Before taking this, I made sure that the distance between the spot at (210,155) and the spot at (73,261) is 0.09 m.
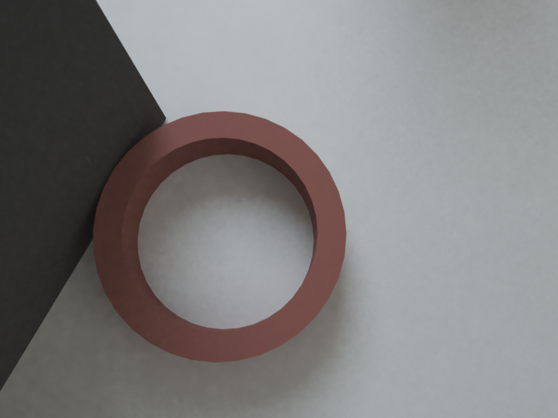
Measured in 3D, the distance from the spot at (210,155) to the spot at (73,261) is 0.09 m.
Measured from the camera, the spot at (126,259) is 0.26 m away.
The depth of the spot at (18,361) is 0.28 m.
